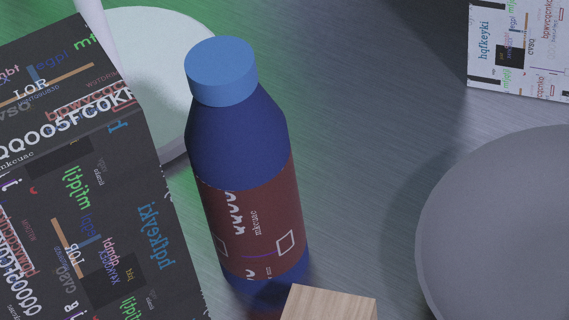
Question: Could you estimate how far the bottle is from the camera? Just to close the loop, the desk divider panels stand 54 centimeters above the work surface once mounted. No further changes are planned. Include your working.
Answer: Real span ≈ 4.6 cm
Endpoints: (194, 175), (292, 155)
Span in the image = √((292 − 194)² + (175 − 155)²) = 100 px
Focal length ≈ 1030 px
Depth = focal length × real span ÷ span in the image = 1030 × 4.6 ÷ 100 = 47.4 cm
